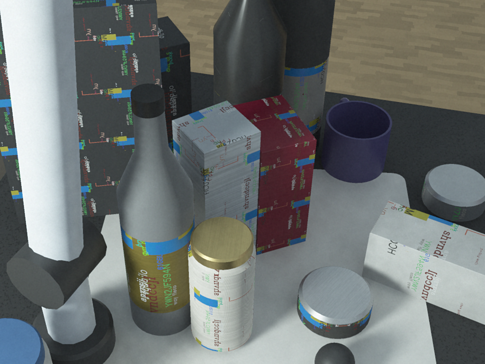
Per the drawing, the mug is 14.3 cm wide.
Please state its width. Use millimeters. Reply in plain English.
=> It's 143 mm.
